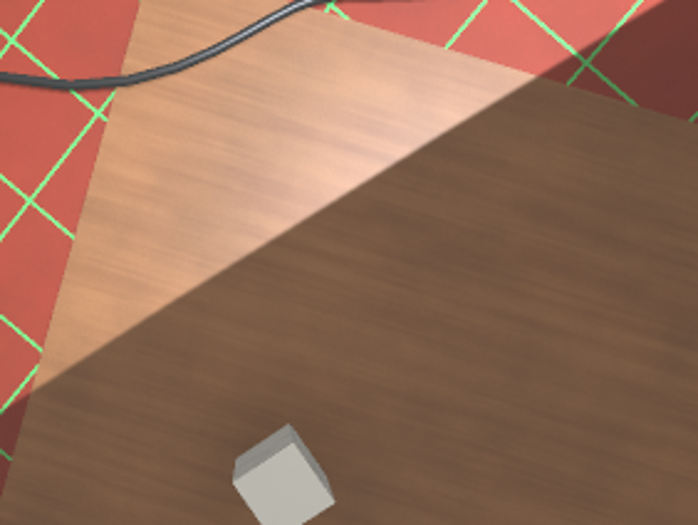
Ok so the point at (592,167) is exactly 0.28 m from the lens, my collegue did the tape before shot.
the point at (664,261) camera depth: 0.28 m
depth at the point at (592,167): 0.28 m
